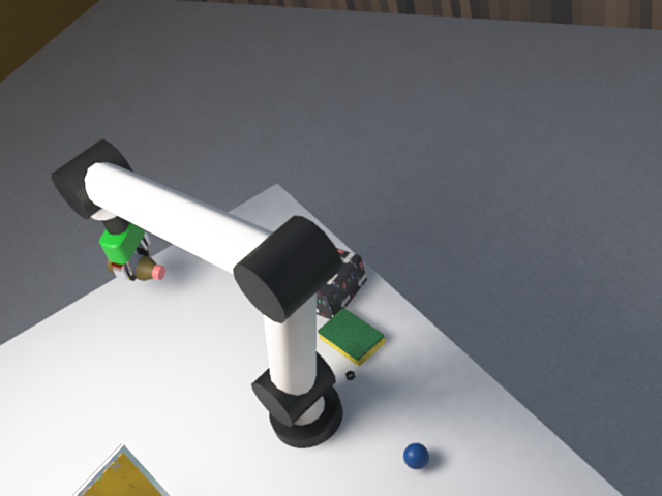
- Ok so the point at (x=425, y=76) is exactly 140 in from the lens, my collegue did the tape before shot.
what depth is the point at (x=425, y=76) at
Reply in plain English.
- It's 140 in, as stated.
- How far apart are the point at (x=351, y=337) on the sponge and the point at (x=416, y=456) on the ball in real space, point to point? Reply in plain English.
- Straight line: 11.9 in.
